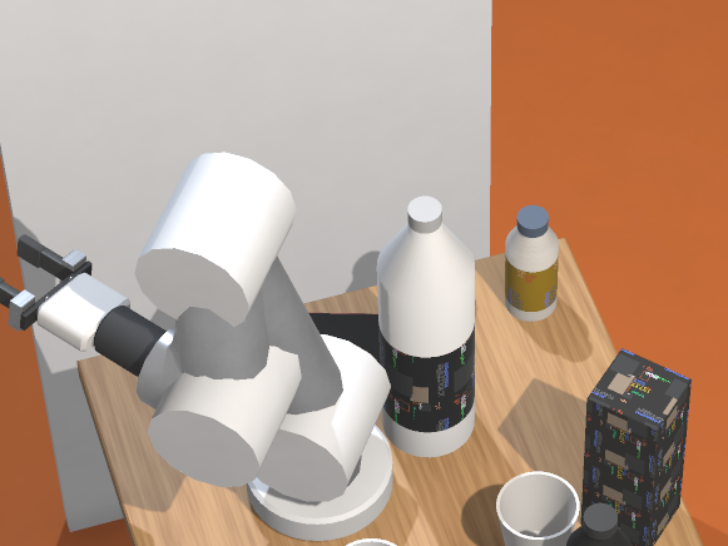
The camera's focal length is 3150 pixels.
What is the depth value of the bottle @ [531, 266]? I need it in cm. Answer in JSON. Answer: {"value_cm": 301}
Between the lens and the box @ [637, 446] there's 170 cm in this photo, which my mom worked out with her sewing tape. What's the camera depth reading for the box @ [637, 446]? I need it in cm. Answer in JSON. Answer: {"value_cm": 170}
